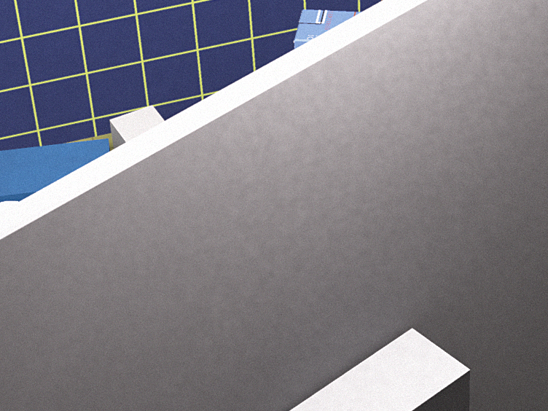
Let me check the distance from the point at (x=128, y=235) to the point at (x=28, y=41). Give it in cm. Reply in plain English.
The vector from the point at (x=128, y=235) to the point at (x=28, y=41) has a length of 103.1 cm.
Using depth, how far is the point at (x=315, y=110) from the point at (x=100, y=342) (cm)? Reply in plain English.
From the point at (x=315, y=110) to the point at (x=100, y=342) it is 8.4 cm.
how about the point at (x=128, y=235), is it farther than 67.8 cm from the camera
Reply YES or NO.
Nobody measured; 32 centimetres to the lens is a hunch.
NO
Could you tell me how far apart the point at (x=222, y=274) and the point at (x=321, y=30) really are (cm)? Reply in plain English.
Measured point to point, the point at (x=222, y=274) and the point at (x=321, y=30) are 54.7 cm apart.
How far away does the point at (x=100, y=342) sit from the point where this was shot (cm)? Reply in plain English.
Relative to the camera, the point at (x=100, y=342) sits at a depth of 48.4 cm.
